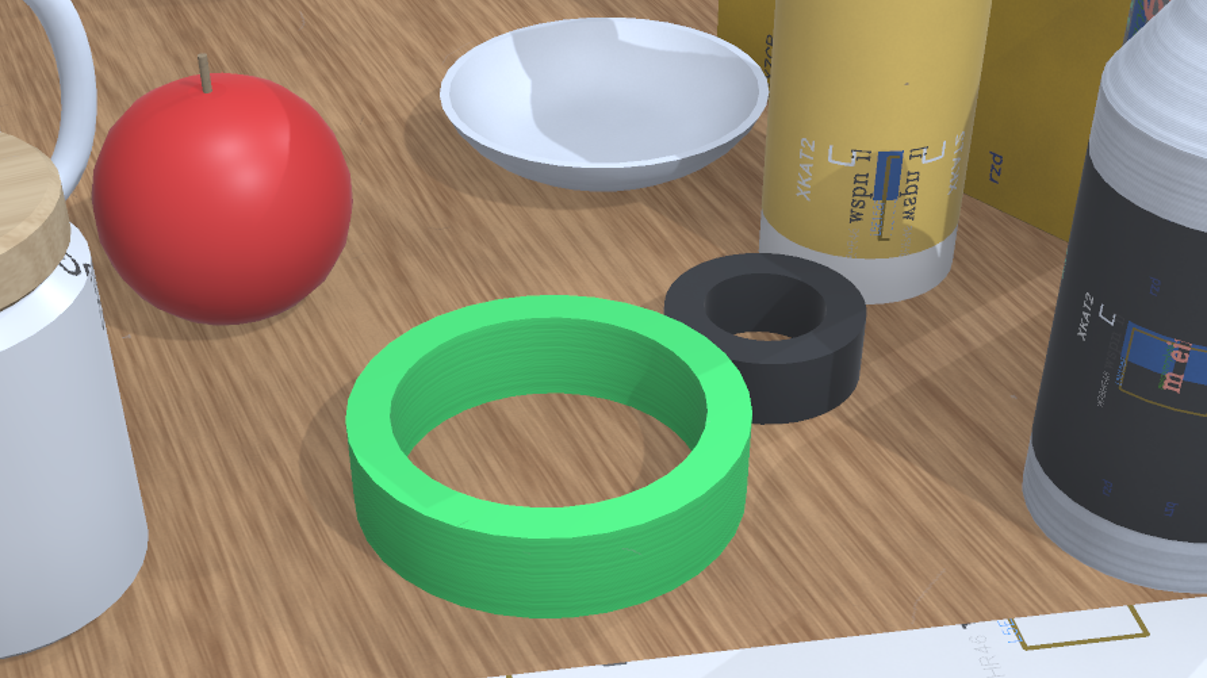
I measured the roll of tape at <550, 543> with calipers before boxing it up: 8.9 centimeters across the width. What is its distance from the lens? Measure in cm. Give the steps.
Real size = 8.9 cm (your figure)
Opposite edges: (349, 456), (748, 456)
Size in pixels = 748 - 349 = 399 px
Focal length ~ 1770 px
Distance from the camera = focal length * real size / size in pixels = 1770 * 8.9 / 399 = 39.5 cm
